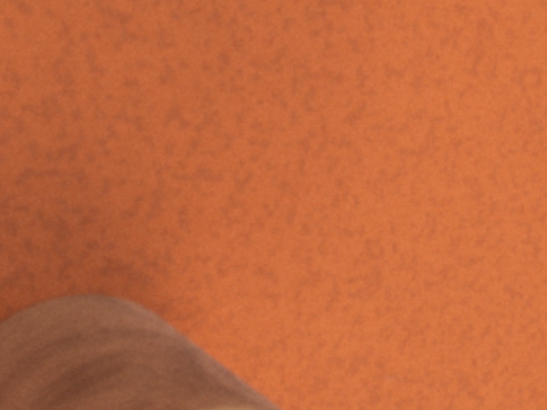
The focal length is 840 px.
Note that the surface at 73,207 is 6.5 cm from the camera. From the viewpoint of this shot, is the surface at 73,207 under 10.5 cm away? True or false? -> True
